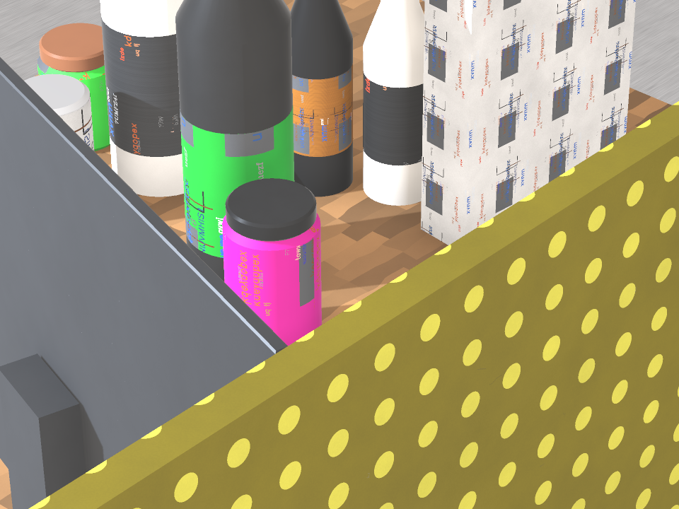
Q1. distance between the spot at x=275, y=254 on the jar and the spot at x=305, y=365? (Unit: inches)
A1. A string stretched from the spot at x=275, y=254 on the jar to the spot at x=305, y=365 would measure 28.5 in.

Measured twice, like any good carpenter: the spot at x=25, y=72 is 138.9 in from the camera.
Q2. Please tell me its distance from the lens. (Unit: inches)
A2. The distance between the lens and the spot at x=25, y=72 is 138.9 in.

